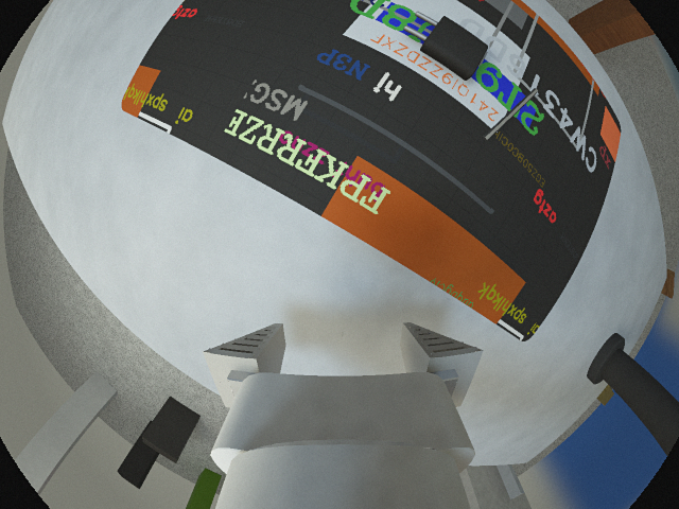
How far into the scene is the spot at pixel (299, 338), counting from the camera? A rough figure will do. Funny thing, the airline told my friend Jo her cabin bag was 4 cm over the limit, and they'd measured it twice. It's roughly 17 cm from the lens.
